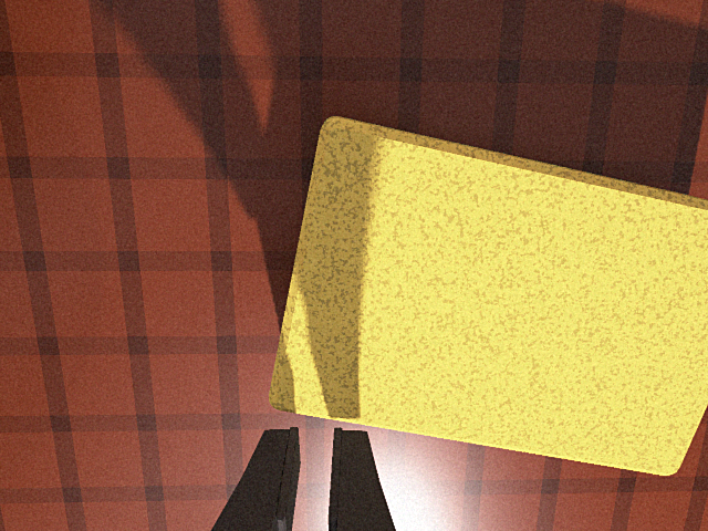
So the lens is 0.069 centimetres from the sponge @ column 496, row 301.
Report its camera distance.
0.069 centimetres can't be right. It looks like about 12.4 centimetres.

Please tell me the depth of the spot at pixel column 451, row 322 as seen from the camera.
12.5 centimetres.

